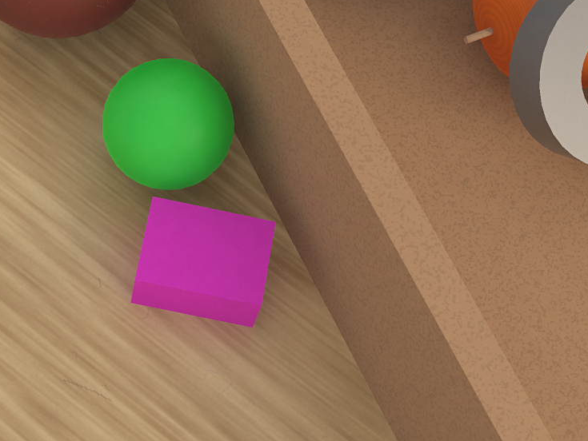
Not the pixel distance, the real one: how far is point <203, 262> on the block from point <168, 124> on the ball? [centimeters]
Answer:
4.5 centimeters
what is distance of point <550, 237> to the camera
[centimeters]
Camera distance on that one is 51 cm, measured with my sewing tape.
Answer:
51 centimeters
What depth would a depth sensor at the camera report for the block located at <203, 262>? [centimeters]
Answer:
46.7 centimeters
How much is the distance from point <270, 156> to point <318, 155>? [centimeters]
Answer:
4.2 centimeters
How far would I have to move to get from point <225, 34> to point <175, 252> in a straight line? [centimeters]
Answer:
7.4 centimeters
